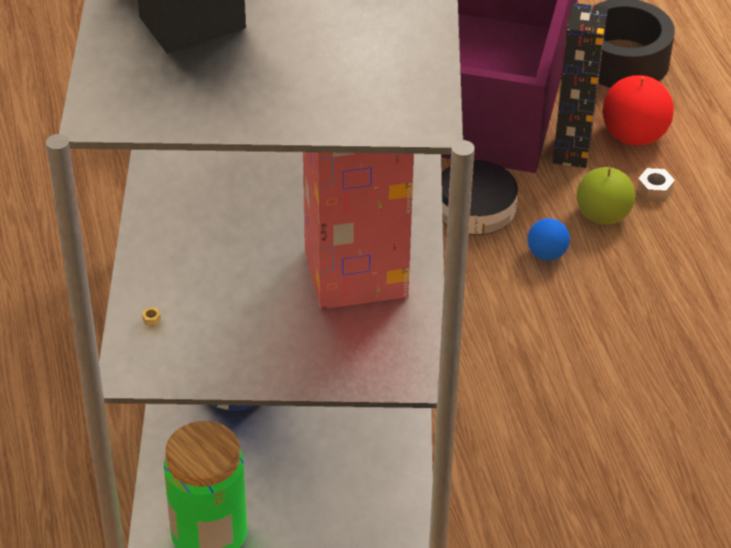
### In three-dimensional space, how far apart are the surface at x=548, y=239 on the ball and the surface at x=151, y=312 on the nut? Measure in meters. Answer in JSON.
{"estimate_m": 0.53}

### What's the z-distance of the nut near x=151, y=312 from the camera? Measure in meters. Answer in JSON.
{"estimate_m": 1.48}

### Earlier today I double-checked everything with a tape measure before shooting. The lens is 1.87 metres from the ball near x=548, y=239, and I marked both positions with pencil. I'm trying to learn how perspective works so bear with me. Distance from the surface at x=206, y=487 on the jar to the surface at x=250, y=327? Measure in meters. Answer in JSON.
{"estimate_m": 0.16}

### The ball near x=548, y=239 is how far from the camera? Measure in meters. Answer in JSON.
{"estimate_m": 1.87}

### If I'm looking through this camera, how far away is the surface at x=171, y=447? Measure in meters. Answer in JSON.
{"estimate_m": 1.56}

